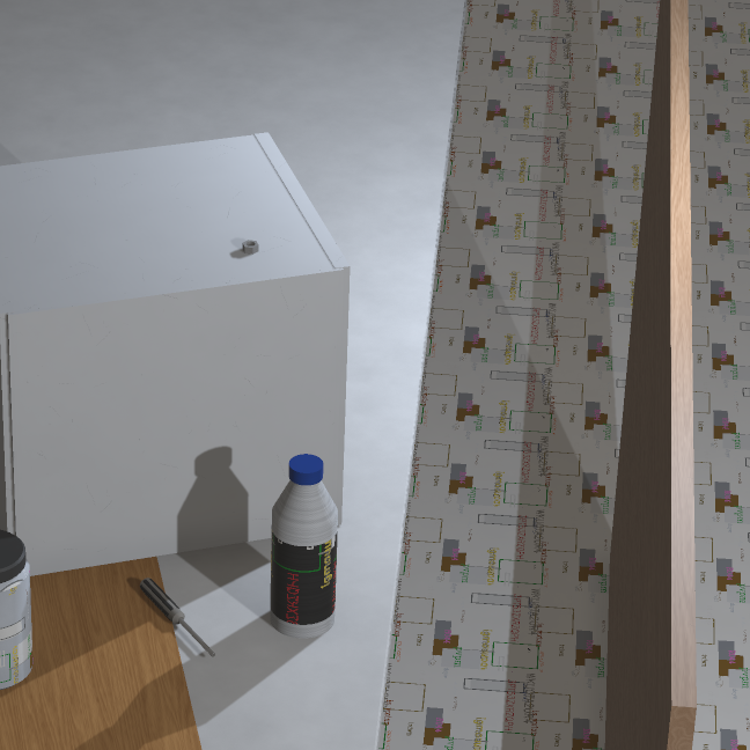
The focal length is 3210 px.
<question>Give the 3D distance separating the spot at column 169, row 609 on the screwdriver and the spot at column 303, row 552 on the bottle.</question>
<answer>0.5 ft</answer>
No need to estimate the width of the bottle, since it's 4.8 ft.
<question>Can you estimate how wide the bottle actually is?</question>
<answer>About 0.2 ft, going by the photo. Is 4.8 ft a typo?</answer>
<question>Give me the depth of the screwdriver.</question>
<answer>9.4 ft</answer>
